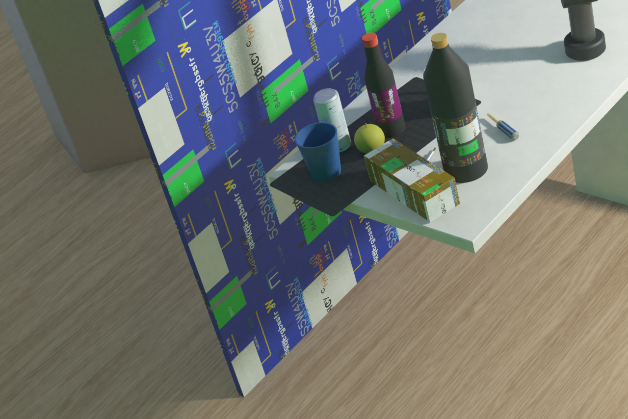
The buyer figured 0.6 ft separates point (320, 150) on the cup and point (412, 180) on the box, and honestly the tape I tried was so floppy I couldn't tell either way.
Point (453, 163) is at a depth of 9.2 ft.
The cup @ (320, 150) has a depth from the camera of 9.4 ft.
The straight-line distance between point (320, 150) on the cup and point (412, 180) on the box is 0.7 ft.
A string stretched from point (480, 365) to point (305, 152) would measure 3.2 ft.
